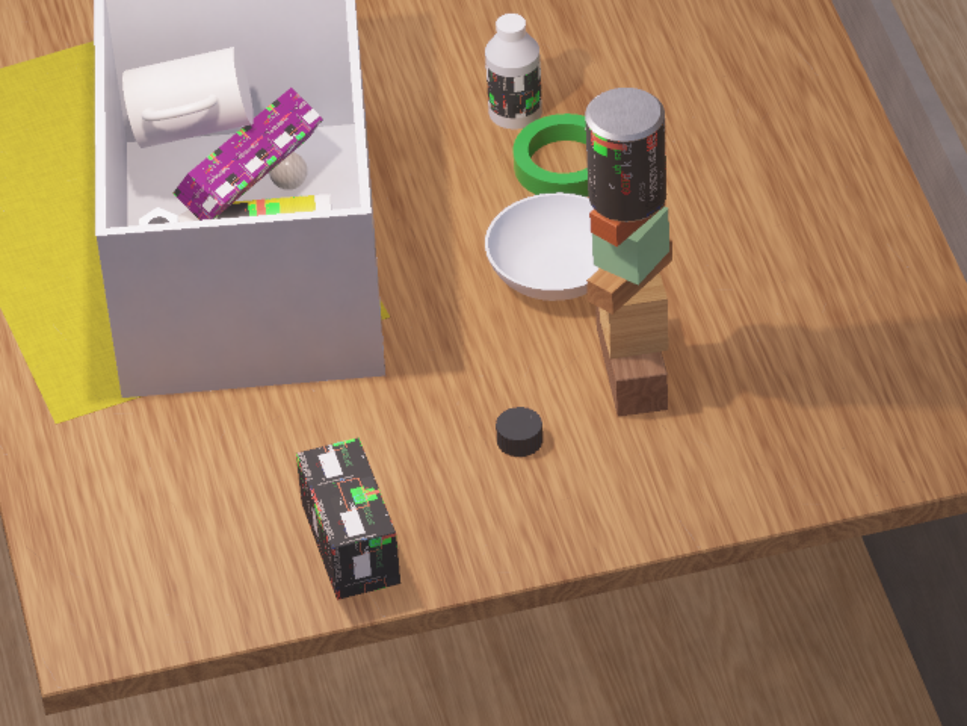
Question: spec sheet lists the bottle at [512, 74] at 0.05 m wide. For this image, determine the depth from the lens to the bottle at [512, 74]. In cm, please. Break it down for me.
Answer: Real span ≈ 5.0 cm (as stated)
Opposite edges: (487, 72), (540, 69)
Span in the image = √((540 - 487)² + (72 - 69)²) = 53 px
Focal length ≈ 4080 px
Distance from the camera = focal length × real span / span in the image = 4080 × 5.0 / 53 = 384.9 cm
